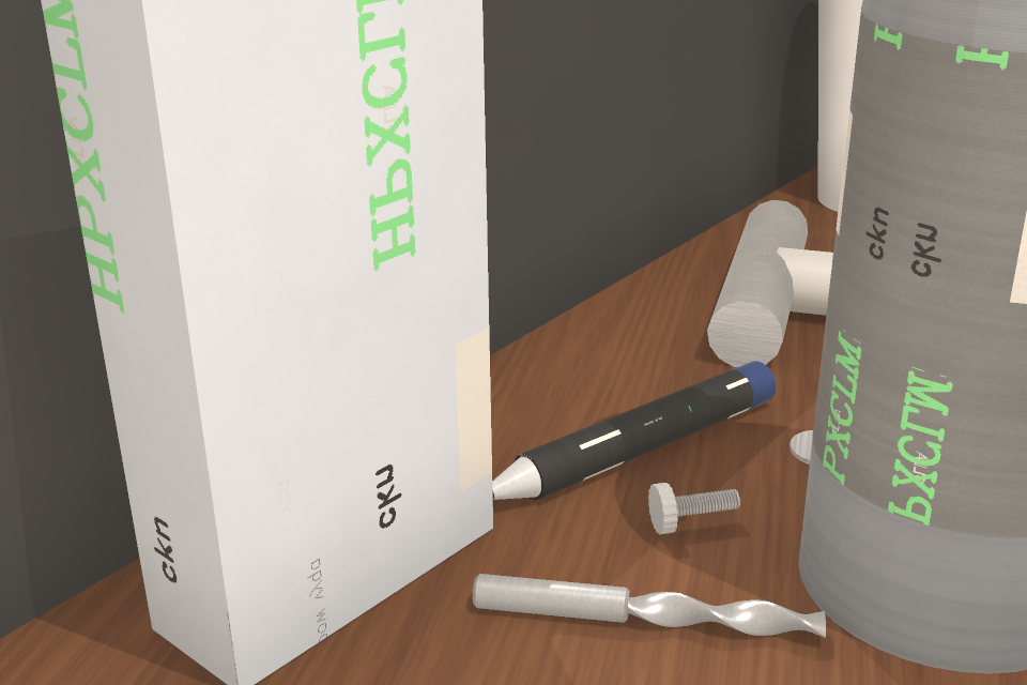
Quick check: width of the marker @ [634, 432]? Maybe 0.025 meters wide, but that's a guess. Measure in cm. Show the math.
Distance ≈ 38.0 cm
Edge pixels: (623, 413), (640, 455)
Apparent span = √((640 − 623)² + (455 − 413)²) = 45 px
Focal length ≈ 1220 px
Physical span = distance × apparent span ÷ focal length = 38.0 × 45 ÷ 1220 = 1.4 cm
